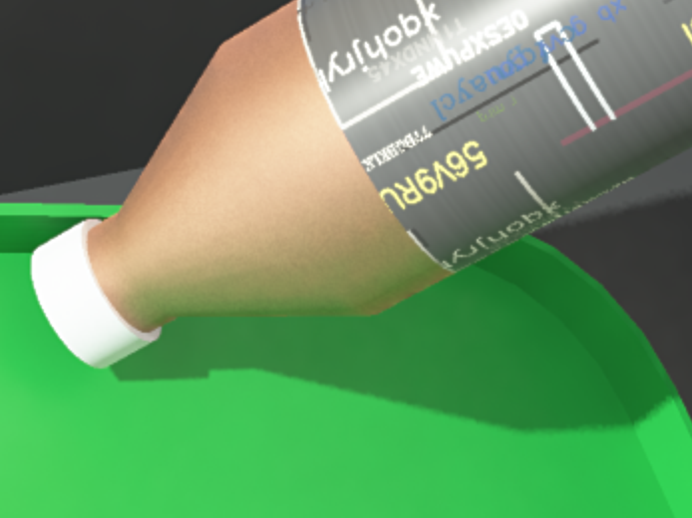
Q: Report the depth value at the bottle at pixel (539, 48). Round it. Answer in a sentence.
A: It's 34 cm away.
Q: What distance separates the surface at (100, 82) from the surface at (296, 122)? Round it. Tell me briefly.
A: 15 cm
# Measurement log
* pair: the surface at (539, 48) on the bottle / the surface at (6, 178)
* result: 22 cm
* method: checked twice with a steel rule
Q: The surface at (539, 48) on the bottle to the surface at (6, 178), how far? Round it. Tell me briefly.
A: 22 cm
